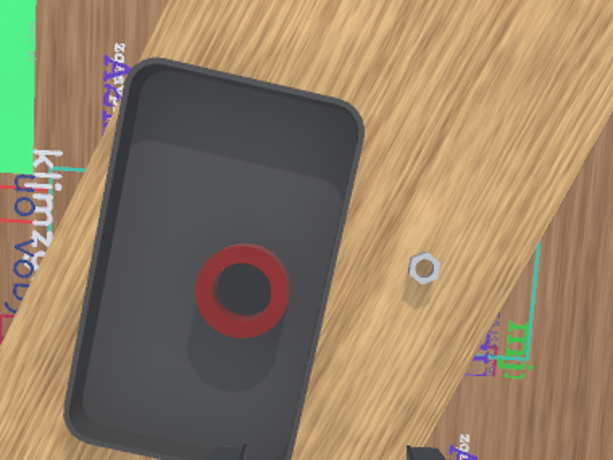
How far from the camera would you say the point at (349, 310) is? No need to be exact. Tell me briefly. 0.4 meters from the camera.
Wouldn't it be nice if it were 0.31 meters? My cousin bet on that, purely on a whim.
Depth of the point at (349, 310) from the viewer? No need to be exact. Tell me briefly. Approximately 0.4 meters.
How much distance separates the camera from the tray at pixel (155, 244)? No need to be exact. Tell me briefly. That's 0.4 meters.
